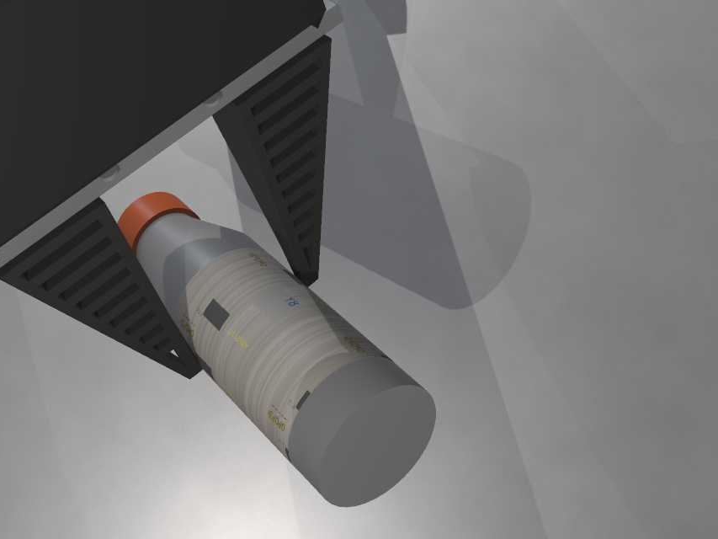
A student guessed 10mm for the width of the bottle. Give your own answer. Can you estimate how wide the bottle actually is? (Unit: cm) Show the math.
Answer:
Distance from the camera ≈ 35.2 cm
Edge pixels: (220, 387), (314, 293)
Size in pixels = √((314 − 220)² + (387 − 293)²) = 133 px
Focal length ≈ 1130 px
Actual size = distance from the camera × size in pixels ÷ focal length = 35.2 × 133 ÷ 1130 = 4.1 cm
